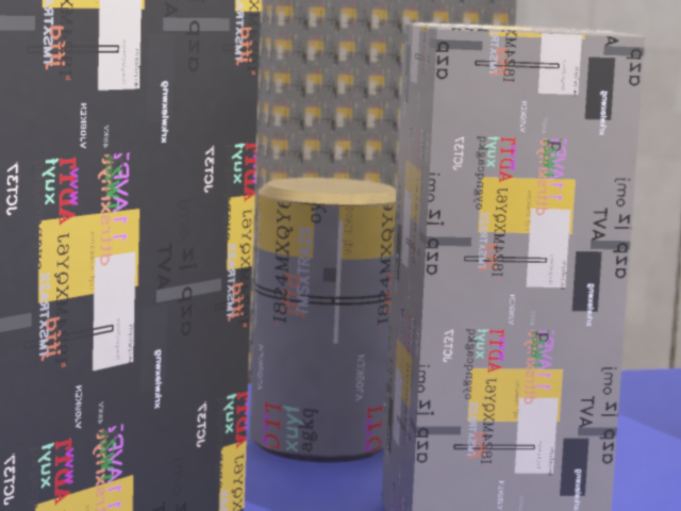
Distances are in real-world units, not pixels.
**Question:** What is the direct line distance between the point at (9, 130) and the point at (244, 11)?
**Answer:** They're about 122 mm apart.

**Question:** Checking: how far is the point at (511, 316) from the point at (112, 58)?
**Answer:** Somewhere around 175 mm.

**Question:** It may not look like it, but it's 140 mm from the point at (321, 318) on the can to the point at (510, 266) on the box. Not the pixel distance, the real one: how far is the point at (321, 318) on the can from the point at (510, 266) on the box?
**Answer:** 140 mm, going by the figure you gave.

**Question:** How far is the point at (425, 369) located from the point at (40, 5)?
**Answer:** It comes to 192 mm.

